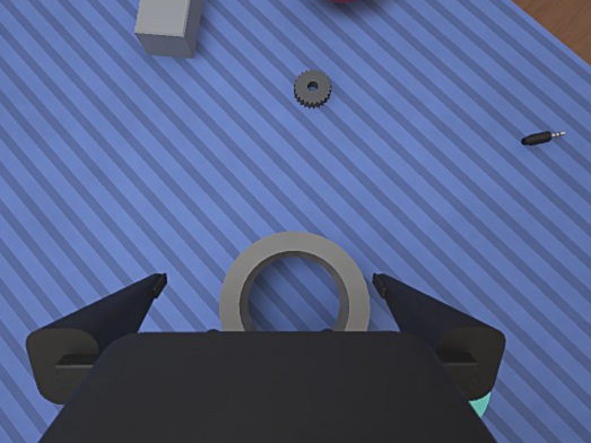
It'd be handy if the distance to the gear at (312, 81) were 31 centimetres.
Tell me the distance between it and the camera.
30.8 centimetres.
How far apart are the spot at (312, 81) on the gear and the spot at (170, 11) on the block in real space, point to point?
13.4 centimetres.
